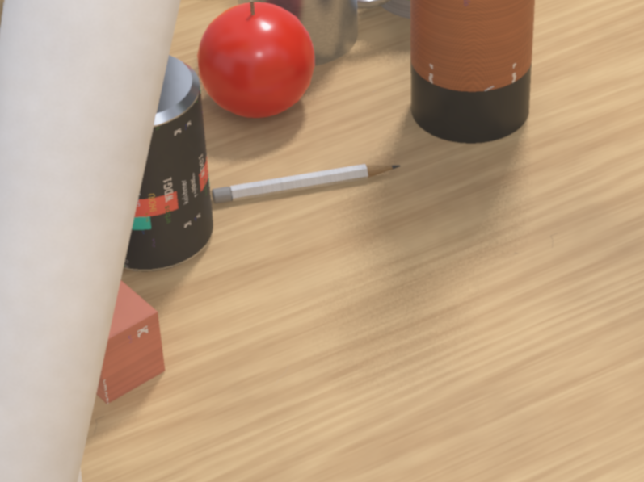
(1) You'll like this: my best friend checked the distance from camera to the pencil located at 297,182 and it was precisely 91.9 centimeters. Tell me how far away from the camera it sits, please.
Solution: 91.9 centimeters.
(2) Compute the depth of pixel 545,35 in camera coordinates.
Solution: 102.6 centimeters.
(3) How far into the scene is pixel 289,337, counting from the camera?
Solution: 83.9 centimeters.
